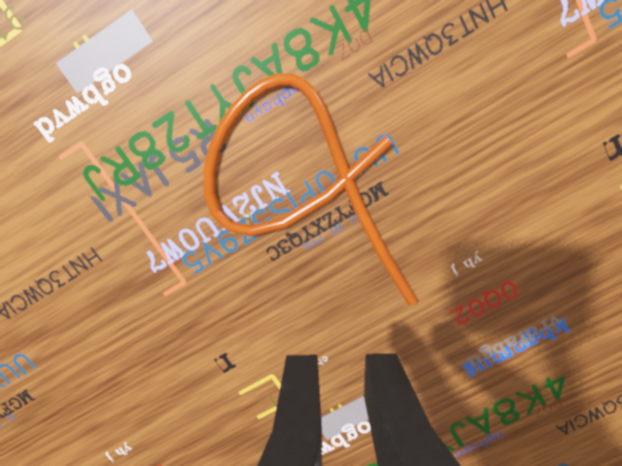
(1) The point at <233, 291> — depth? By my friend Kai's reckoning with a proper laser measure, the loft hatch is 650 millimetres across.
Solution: around 240 millimetres
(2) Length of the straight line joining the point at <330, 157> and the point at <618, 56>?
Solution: around 145 millimetres
